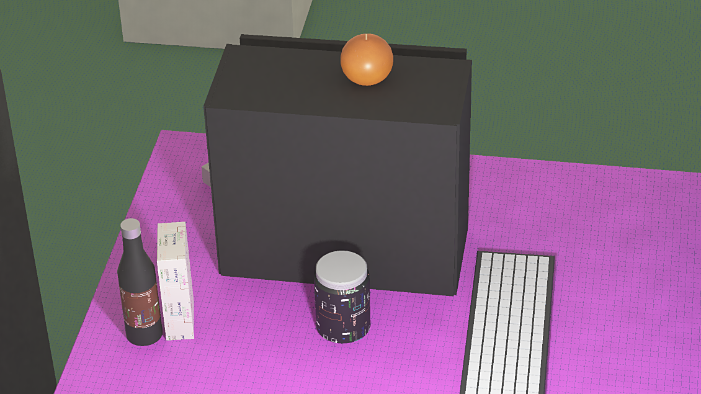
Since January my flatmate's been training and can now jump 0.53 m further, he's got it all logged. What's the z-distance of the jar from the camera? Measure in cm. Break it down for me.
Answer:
Physical size ≈ 14.9 cm
Edge pixels: (341, 250), (343, 343)
Apparent size = √((343 − 341)² + (343 − 250)²) = 93 px
Focal length ≈ 1830 px
Depth = focal length × physical size / apparent size = 1830 × 14.9 / 93 = 293.2 cm
